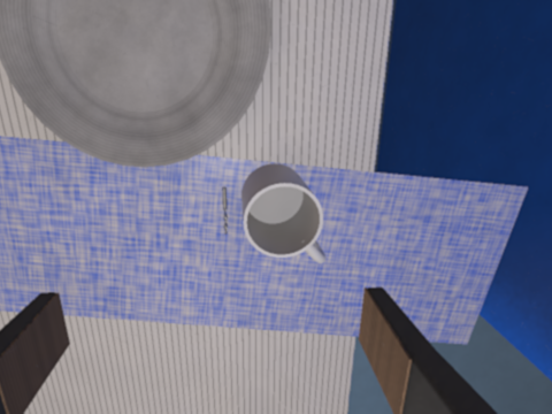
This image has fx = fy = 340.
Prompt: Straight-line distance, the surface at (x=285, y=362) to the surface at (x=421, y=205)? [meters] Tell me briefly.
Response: 0.258 metres

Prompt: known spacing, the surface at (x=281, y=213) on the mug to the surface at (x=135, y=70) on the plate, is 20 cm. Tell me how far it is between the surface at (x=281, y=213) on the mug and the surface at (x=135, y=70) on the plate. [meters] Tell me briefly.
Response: You said it's 0.2 metres.

